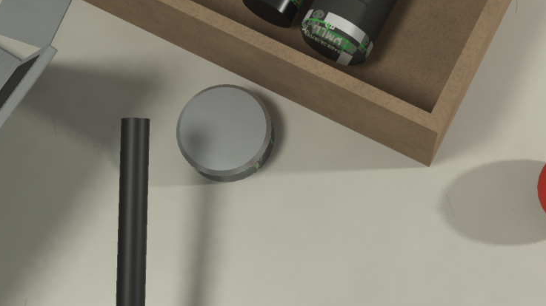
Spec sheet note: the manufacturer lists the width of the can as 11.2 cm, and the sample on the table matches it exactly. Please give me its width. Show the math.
Real size ≈ 11.2 cm (given)
There's nothing to calculate: the width is 11.2 cm.
